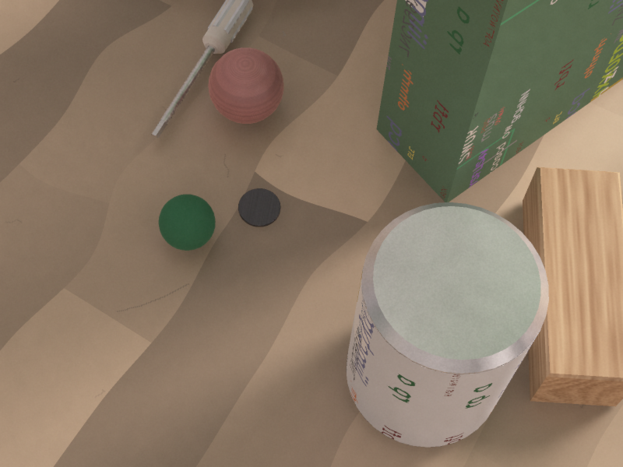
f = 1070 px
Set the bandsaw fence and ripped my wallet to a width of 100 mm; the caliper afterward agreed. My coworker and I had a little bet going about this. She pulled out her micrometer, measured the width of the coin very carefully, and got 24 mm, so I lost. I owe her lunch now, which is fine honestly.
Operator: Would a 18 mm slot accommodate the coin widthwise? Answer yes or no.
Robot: no
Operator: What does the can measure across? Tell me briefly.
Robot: Width-wise, the can comes in at 81 mm.
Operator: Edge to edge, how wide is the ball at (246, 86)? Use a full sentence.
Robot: The width across the ball at (246, 86) works out to 43 mm.
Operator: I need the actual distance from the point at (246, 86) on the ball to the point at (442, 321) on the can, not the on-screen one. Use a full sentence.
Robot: The straight-line distance between the point at (246, 86) on the ball and the point at (442, 321) on the can is 217 mm.
